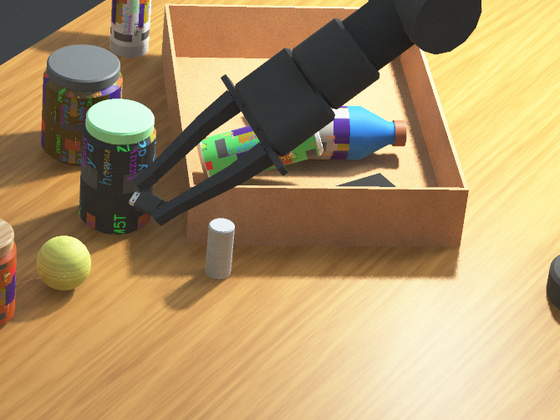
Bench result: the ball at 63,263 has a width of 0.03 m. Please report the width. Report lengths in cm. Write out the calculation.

Real span = 3.0 cm (as stated)
So the width is 3.0 cm.
